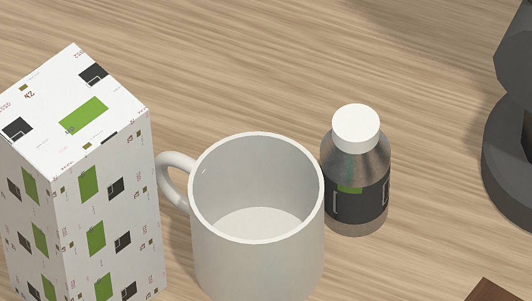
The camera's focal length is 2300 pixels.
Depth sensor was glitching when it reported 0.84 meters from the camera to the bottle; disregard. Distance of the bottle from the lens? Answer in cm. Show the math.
Real span ~ 4.3 cm
Edge pixels: (321, 170), (389, 170)
Span in the image = 389 - 321 = 68 px
Distance = focal length * real span / span in the image = 2300 * 4.3 / 68 = 145.4 cm
